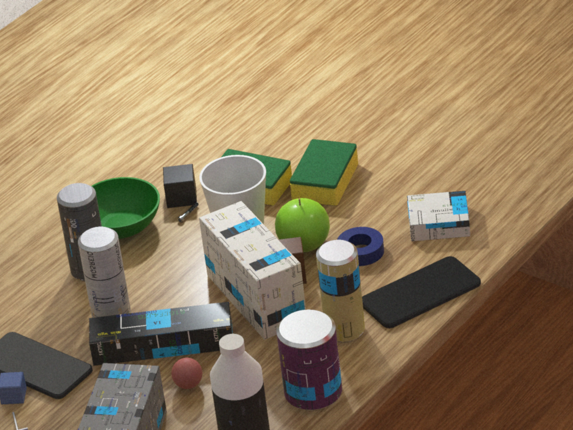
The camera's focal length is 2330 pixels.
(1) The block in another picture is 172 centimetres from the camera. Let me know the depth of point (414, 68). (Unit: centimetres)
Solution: 354 centimeters.
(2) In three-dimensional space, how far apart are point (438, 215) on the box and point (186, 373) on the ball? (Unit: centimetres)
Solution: 45 centimeters.
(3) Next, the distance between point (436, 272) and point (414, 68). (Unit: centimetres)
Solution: 51 centimeters.
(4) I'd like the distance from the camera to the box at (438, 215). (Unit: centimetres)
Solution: 319 centimeters.
